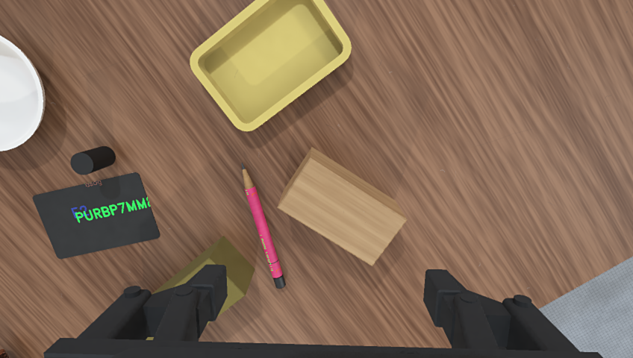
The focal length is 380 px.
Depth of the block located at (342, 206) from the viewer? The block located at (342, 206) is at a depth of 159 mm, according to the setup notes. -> I'll go with the given 159 mm.
